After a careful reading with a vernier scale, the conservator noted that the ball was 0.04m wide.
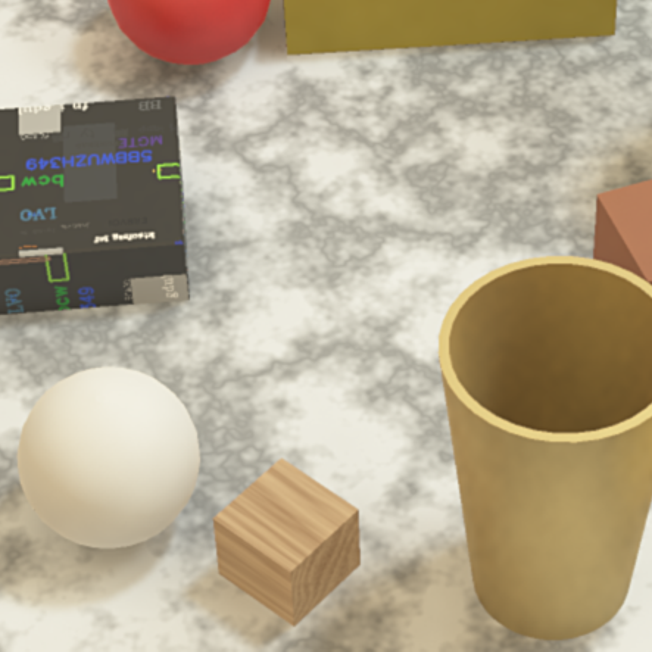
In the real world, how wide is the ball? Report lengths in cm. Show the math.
Physical size = 4.0 cm, as given
Answer: 4.0 cm
